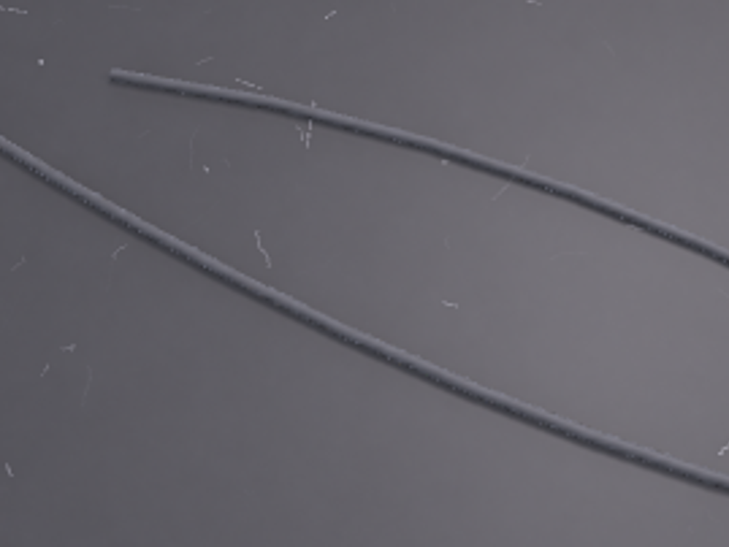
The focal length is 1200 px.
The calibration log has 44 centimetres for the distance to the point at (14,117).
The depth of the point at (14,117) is 44 centimetres.
